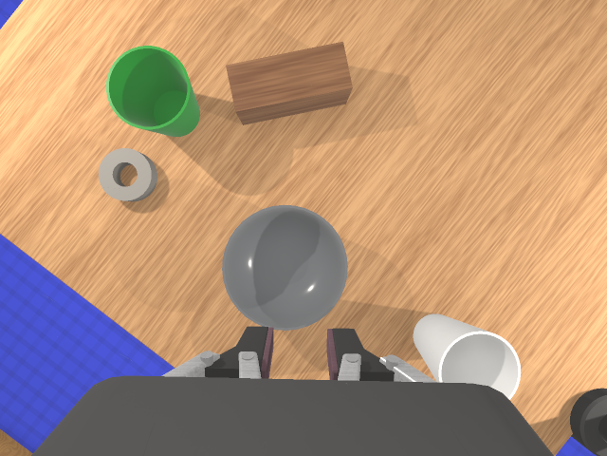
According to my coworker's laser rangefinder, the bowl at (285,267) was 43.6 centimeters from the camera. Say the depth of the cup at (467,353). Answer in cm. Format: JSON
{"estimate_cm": 41.5}
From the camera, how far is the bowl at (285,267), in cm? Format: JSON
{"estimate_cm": 43.6}
